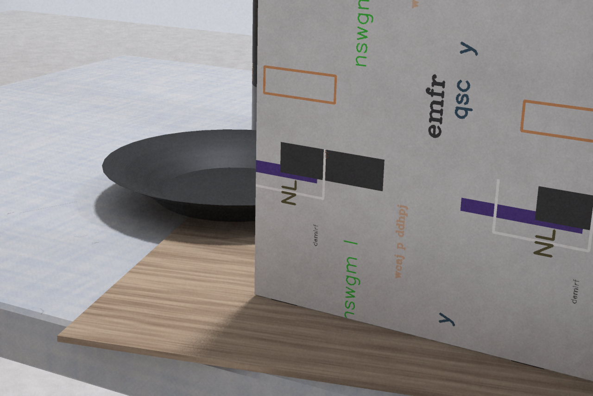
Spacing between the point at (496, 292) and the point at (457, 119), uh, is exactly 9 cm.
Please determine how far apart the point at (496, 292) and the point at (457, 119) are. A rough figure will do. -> 9 cm
